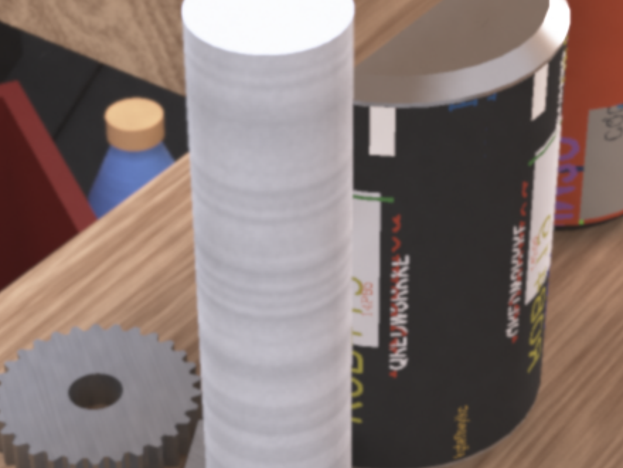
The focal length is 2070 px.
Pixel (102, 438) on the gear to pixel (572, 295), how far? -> ~13.3 cm.
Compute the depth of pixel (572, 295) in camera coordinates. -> ~53.7 cm.
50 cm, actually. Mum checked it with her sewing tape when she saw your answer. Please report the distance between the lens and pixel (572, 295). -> 50 cm.
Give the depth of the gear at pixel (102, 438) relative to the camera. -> ~44.7 cm.
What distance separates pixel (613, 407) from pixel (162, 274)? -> ~11.6 cm.
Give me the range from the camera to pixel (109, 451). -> ~44.4 cm.
